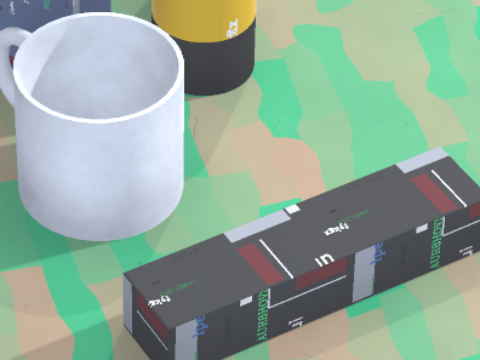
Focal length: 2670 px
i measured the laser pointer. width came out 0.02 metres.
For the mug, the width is 0.09 metres.
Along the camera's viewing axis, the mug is 1.4 metres out.
